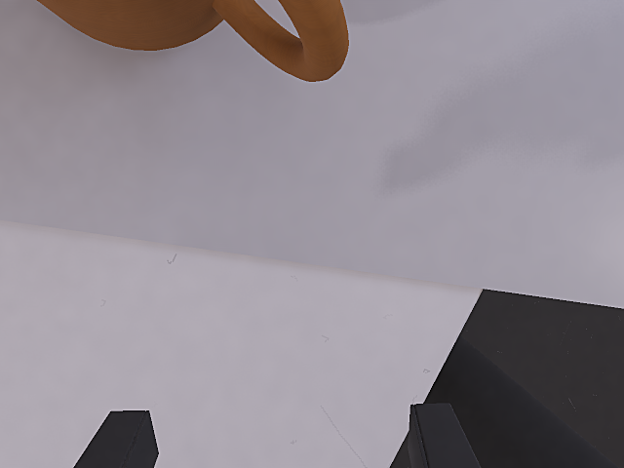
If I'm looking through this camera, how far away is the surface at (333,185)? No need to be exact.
18 centimetres.
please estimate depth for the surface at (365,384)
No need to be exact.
20 centimetres.
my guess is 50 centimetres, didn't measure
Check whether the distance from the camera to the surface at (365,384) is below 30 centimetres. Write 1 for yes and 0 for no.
1
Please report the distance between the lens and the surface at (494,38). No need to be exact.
18 centimetres.
